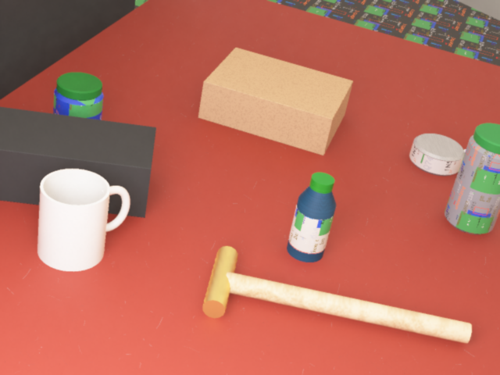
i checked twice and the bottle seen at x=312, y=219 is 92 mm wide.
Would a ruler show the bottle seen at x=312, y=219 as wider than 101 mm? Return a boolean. False
